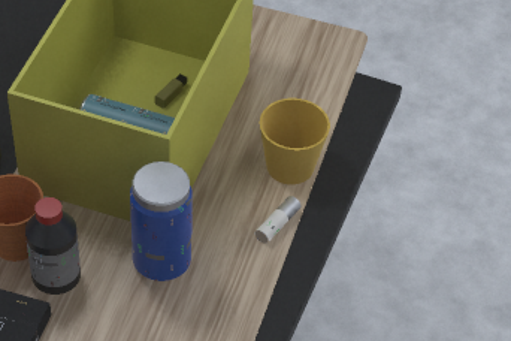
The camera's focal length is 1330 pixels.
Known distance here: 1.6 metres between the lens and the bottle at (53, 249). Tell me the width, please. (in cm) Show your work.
Depth = 160.0 cm (given)
Edges: (27, 248), (77, 243)
Size in pixels = sqrt((77 - 27)**2 + (248 - 243)**2) = 50 px
Real size = depth * size in pixels / focal length = 160.0 * 50 / 1330 = 6.0 cm
